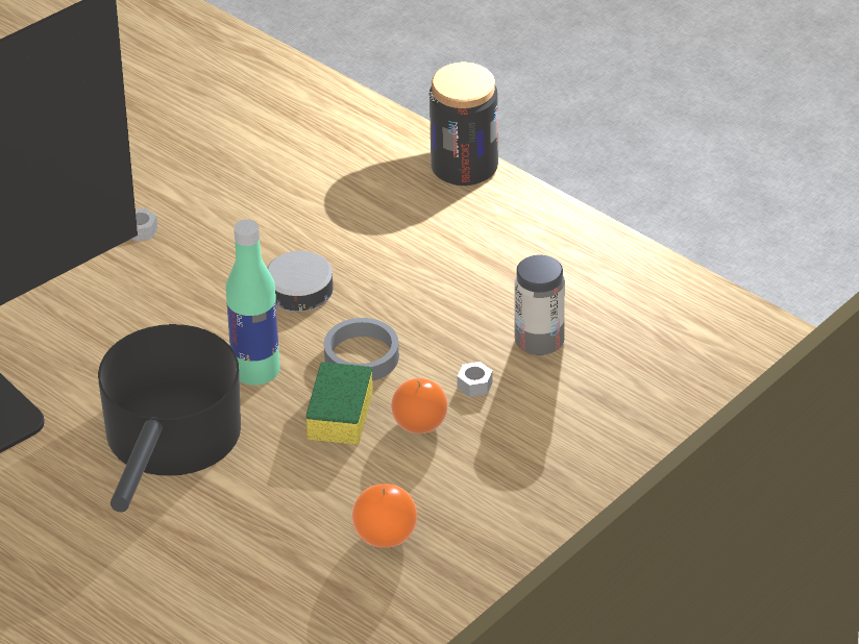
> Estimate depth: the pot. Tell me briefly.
Somewhere near 15.4 ft.
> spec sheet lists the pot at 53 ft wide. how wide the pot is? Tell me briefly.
That 53 ft doesn't fit this picture. I'd estimate 0.5 ft.
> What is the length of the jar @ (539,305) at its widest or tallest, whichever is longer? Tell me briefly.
Estimated 0.4 ft.
